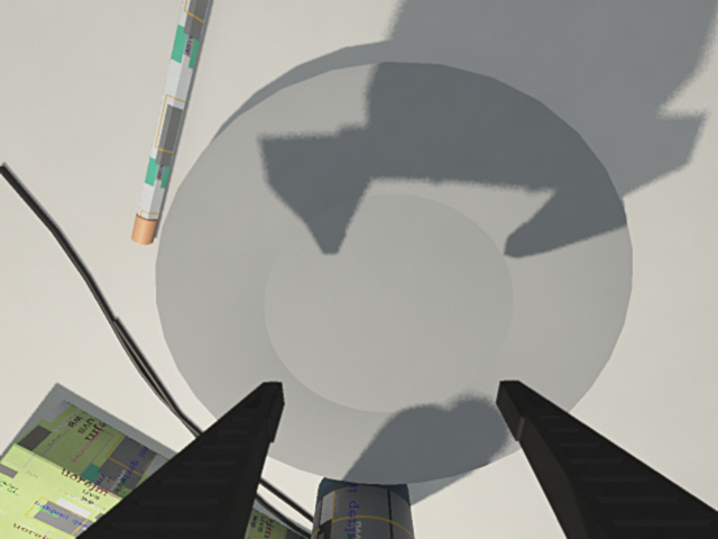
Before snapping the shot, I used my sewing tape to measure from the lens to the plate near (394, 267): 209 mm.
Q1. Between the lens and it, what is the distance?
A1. 209 mm

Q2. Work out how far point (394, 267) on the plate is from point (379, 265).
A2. 10 mm

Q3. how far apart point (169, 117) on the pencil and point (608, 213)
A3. 249 mm

